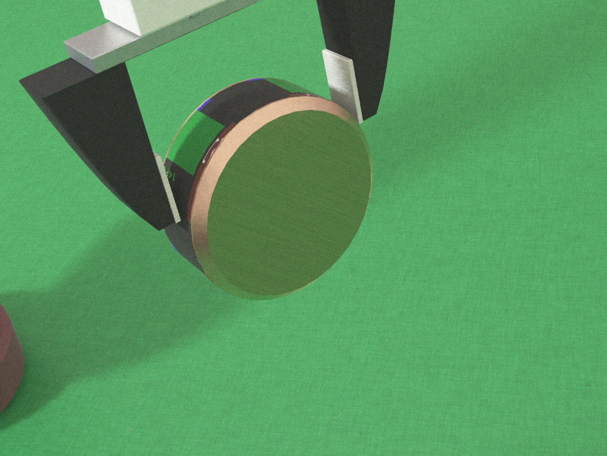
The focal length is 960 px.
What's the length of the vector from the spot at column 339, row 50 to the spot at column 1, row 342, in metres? 0.328 meters
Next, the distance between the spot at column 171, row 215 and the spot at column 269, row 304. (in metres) 0.298 meters
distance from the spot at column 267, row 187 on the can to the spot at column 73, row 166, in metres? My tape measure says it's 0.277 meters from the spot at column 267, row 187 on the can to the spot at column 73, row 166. 0.277 meters
